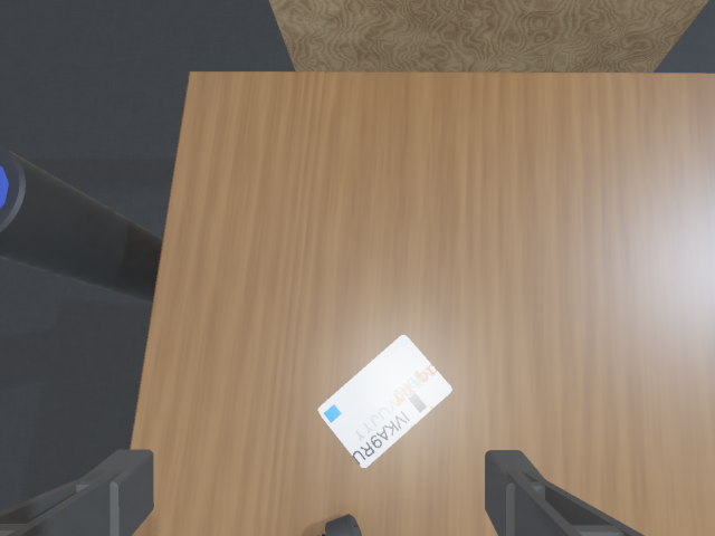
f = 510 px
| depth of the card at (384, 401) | 371 millimetres. |
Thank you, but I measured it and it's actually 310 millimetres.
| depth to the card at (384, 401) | 310 millimetres. |
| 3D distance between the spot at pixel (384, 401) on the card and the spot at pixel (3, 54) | 1327 millimetres. |
